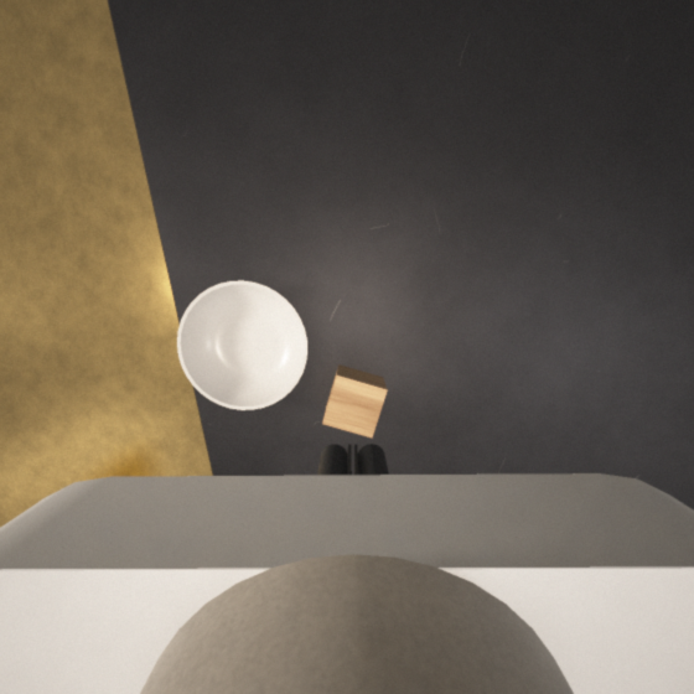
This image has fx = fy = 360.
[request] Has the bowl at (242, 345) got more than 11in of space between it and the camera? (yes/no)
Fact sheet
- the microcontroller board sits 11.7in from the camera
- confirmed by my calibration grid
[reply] yes
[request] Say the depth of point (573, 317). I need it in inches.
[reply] 13.4
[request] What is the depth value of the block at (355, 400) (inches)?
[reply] 12.2
